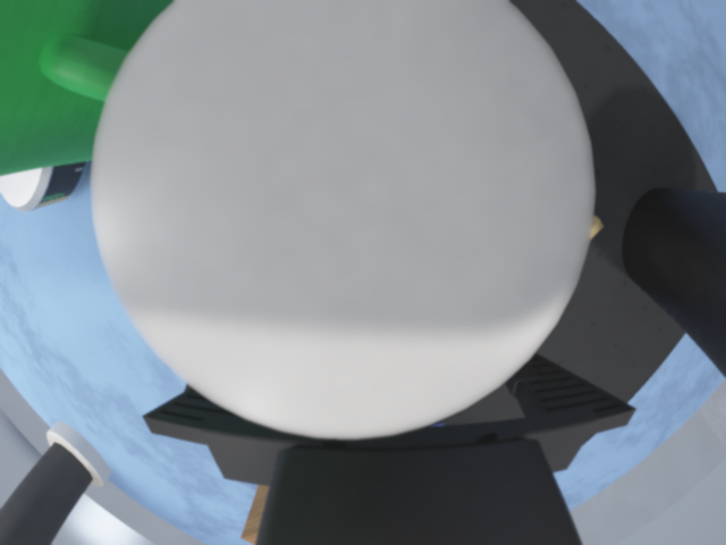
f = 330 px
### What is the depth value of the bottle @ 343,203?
1.5 cm.

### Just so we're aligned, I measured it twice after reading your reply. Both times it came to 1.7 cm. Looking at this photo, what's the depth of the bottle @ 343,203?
1.7 cm.

